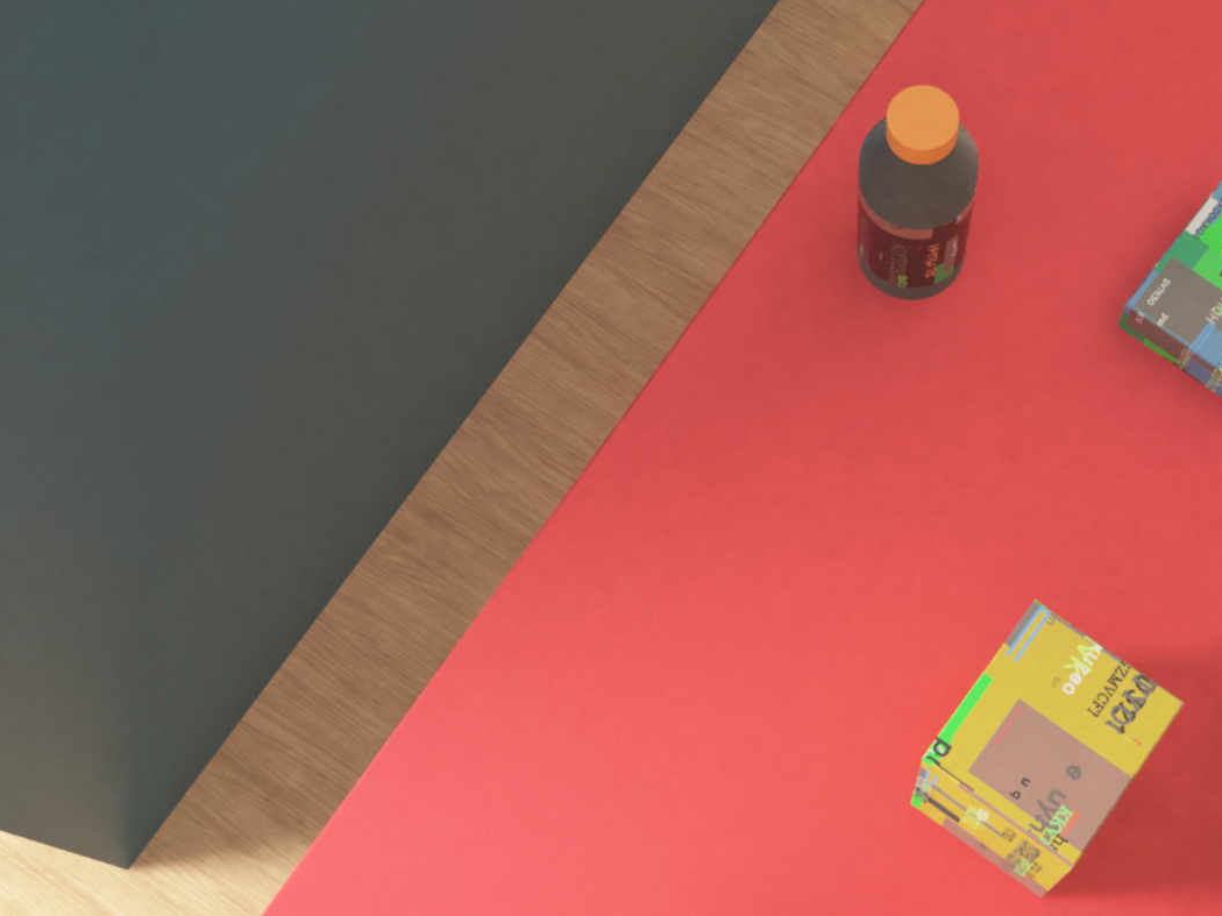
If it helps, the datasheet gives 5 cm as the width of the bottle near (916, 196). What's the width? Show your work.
Real size = 5.0 cm (as stated)
No estimate is needed, so the answer is 5.0 cm.
